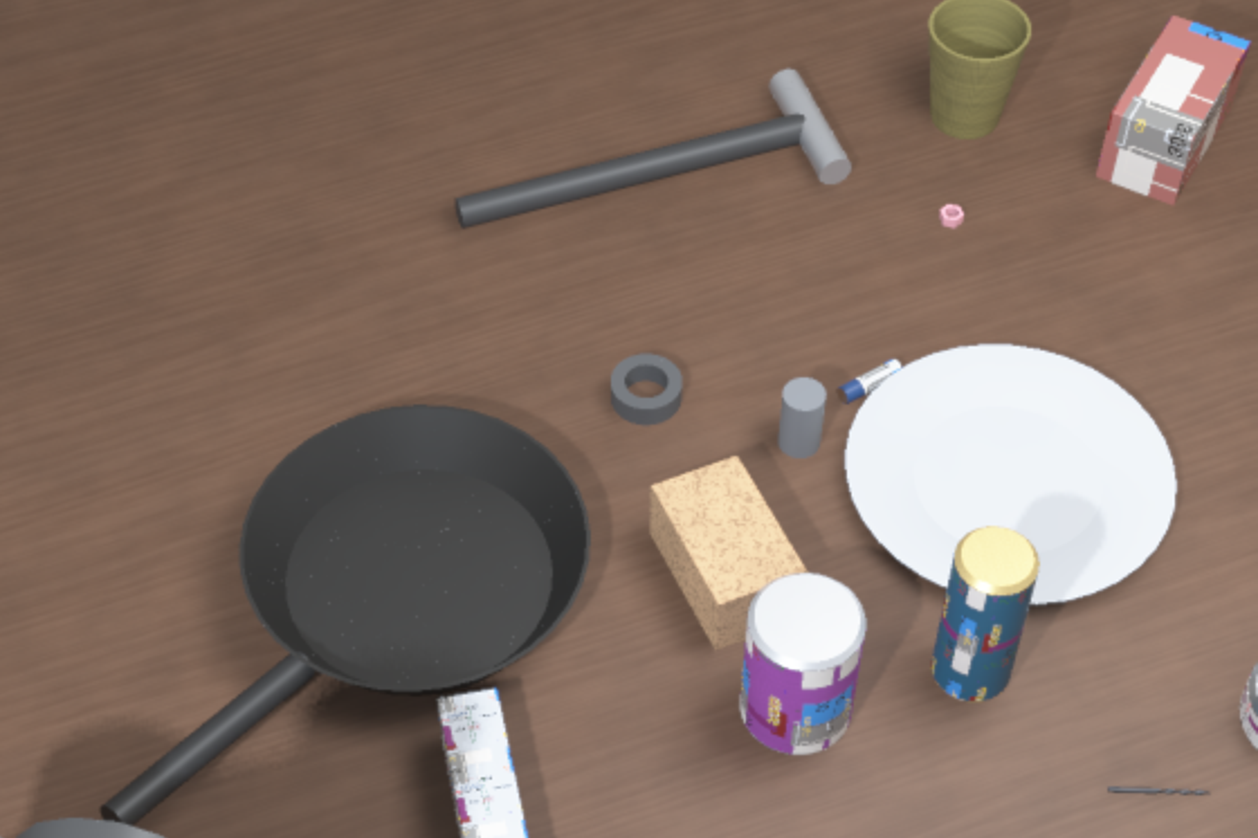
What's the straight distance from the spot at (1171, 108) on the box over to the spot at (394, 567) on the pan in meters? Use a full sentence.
Measured in 3D, the distance from the spot at (1171, 108) on the box to the spot at (394, 567) on the pan is 0.7 meters.

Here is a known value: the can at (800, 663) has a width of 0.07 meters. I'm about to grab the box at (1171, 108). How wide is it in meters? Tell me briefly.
In reality, the box at (1171, 108) is 0.08 meters wide.

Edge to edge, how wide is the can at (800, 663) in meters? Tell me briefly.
Measured across, the can at (800, 663) comes to 0.07 meters.

